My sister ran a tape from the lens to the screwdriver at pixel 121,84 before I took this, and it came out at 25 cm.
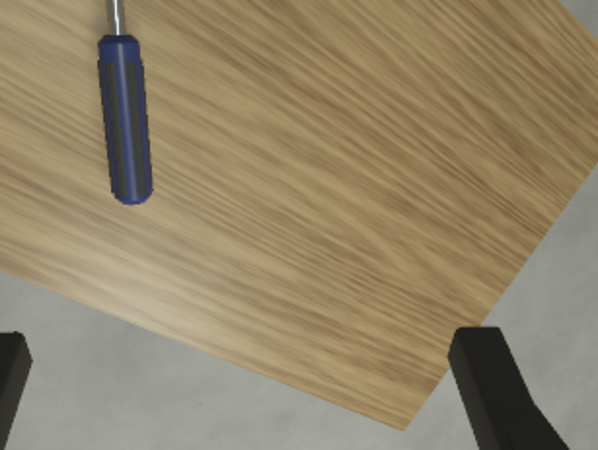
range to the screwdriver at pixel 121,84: 25 cm.
